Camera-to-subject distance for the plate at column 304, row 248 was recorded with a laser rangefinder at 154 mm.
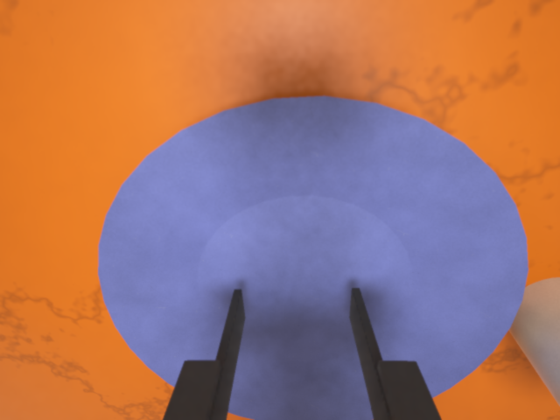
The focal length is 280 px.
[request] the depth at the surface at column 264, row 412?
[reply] 201 mm
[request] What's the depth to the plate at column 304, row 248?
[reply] 154 mm
